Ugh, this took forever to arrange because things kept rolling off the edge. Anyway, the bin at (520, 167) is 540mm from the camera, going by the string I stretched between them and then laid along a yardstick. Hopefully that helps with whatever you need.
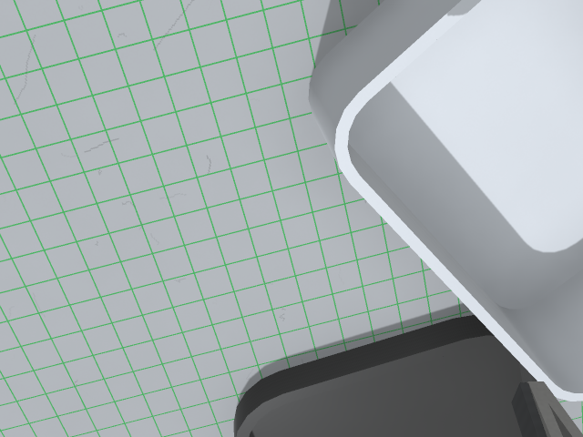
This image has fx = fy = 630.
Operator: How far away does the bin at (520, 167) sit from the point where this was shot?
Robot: 540mm
